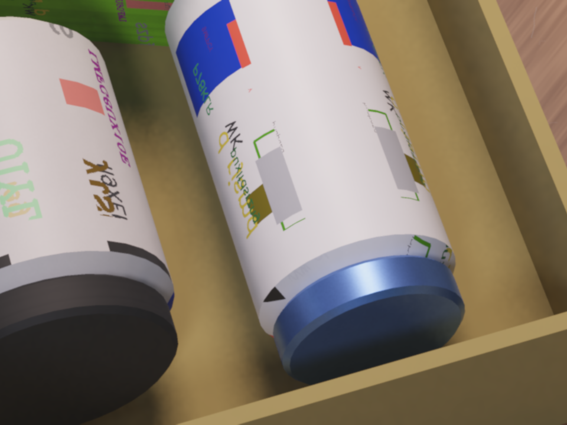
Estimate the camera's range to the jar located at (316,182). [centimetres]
The depth is 73.2 cm.
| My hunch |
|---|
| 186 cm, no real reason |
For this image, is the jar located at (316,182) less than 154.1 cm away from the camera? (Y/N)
Y.
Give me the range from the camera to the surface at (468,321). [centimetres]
Estimated at 78.1 cm.
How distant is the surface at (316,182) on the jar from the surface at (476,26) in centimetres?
Around 8.9 cm.
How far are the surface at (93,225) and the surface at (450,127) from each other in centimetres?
That's roughly 16.7 cm.
